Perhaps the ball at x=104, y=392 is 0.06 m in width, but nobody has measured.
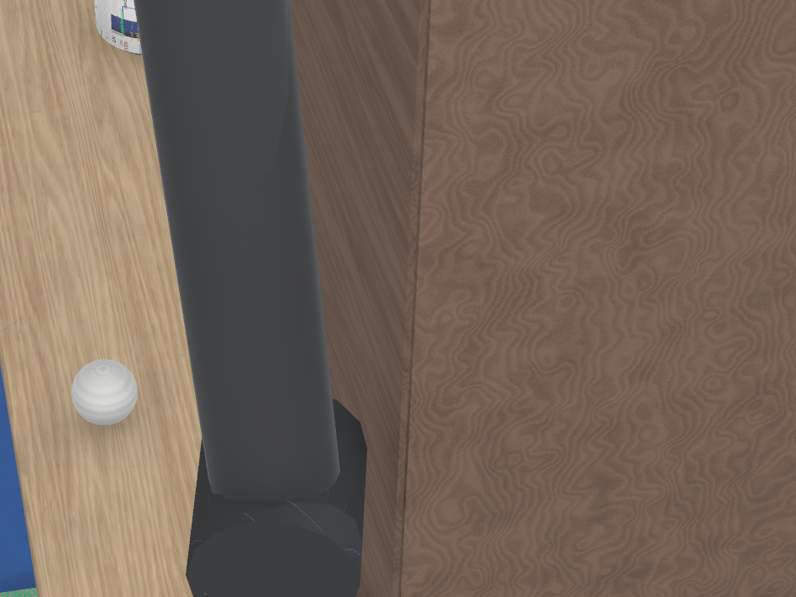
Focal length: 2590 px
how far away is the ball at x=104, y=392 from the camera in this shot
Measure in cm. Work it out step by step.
Actual span ≈ 3.9 cm
Endpoints: (72, 392), (137, 392)
Span in the image = 137 - 72 = 65 px
Depth = focal length · actual span / span in the image = 2590 · 3.9 / 65 = 155.4 cm
